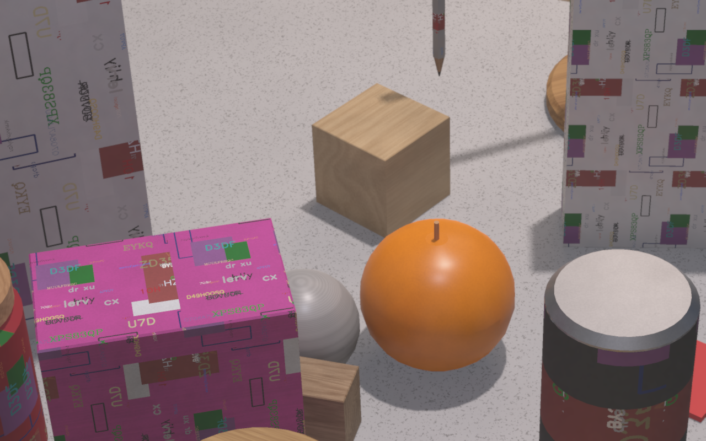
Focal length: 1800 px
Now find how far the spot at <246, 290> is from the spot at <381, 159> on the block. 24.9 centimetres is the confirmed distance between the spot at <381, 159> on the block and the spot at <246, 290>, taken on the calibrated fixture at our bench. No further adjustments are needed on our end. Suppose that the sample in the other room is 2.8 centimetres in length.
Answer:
24.9 centimetres
